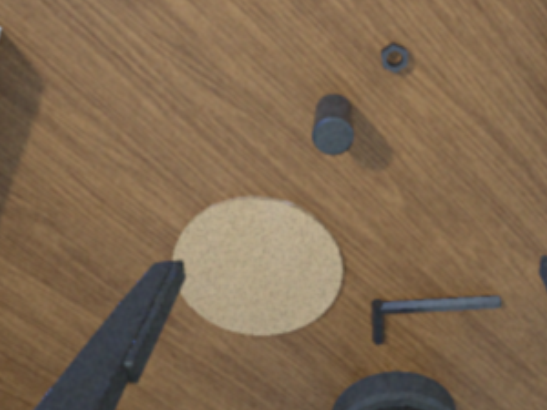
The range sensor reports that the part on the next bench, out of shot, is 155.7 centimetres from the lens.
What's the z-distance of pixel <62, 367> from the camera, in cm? 41.1
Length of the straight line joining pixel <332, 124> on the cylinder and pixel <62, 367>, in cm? 26.4
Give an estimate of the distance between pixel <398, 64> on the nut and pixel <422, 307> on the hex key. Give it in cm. 15.8
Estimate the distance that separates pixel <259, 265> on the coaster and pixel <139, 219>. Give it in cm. 7.4
